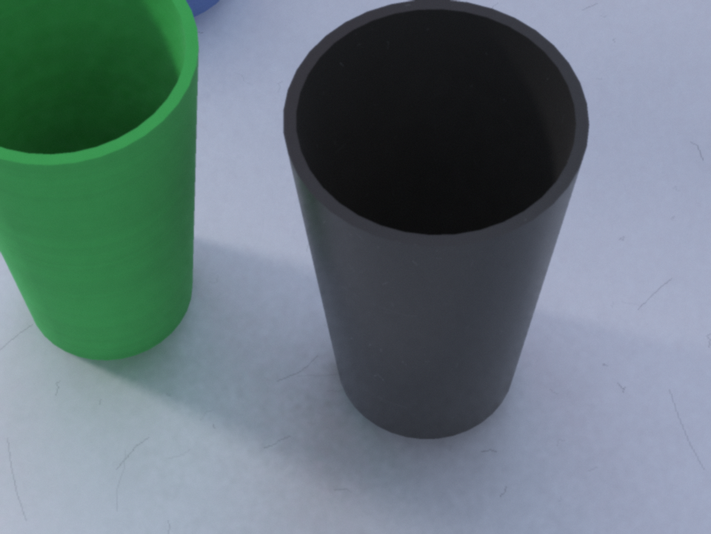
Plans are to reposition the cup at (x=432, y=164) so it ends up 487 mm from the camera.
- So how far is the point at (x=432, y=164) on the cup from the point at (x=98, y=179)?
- Approximately 96 mm
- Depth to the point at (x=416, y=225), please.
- Approximately 536 mm
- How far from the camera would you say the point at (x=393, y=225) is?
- Approximately 533 mm
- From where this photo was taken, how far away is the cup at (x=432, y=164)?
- Approximately 516 mm
